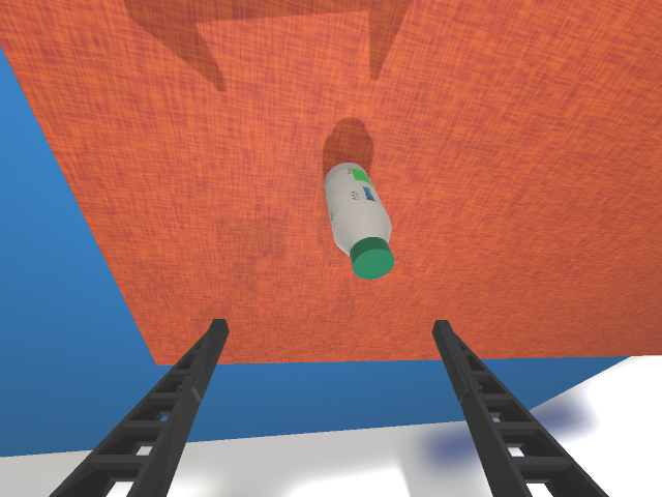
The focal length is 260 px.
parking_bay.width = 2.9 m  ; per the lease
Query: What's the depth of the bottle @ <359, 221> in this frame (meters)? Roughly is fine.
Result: 0.19
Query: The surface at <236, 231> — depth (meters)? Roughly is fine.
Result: 0.3
